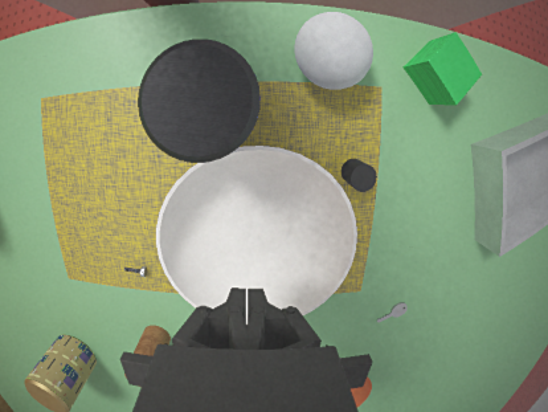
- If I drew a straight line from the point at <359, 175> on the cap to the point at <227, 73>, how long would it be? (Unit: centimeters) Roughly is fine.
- 16 centimeters or so.
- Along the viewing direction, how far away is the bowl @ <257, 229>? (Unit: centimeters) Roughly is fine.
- Looks like 29 centimeters.
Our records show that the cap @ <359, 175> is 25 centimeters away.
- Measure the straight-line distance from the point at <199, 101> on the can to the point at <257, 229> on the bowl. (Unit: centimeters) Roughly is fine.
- Straight line: 17 centimeters.
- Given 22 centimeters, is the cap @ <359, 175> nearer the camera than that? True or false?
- False.
